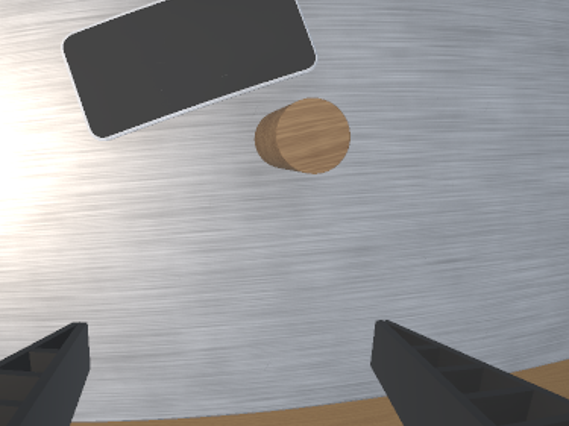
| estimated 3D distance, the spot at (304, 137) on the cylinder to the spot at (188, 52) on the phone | 4 inches |
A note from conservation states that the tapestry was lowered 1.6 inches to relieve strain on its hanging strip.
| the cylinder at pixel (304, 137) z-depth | 10 inches |
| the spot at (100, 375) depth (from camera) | 13 inches |
